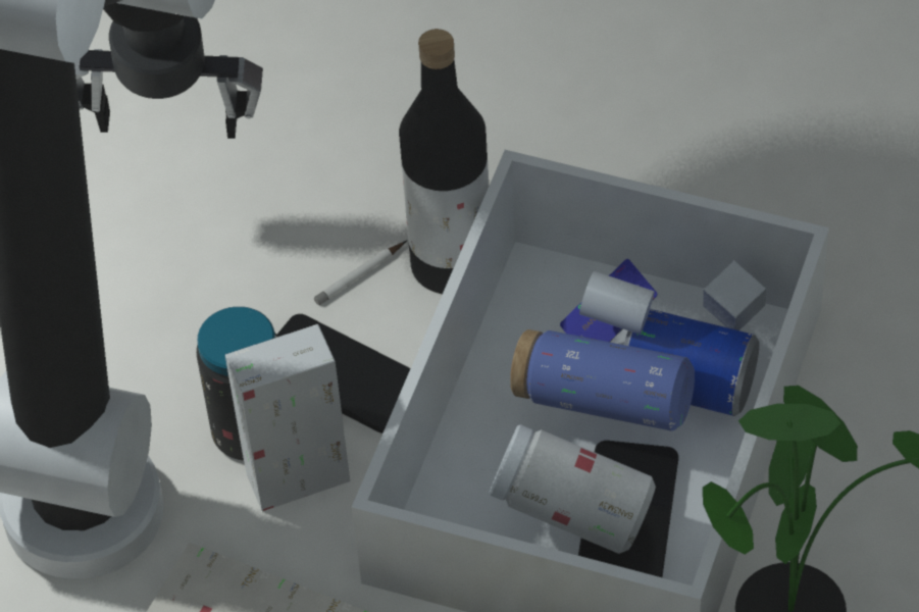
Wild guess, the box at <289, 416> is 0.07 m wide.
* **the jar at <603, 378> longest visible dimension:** 0.16 m
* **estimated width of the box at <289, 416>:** 0.09 m
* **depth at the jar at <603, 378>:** 2.62 m
